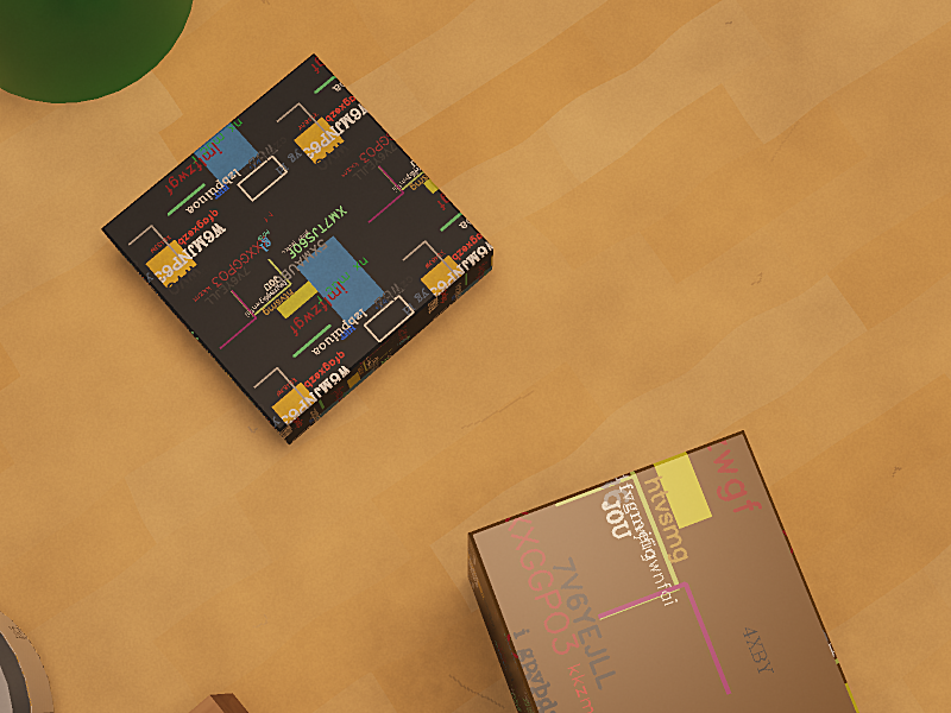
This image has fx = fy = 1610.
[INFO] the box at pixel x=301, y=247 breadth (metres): 0.086
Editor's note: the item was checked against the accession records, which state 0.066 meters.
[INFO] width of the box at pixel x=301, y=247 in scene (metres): 0.066
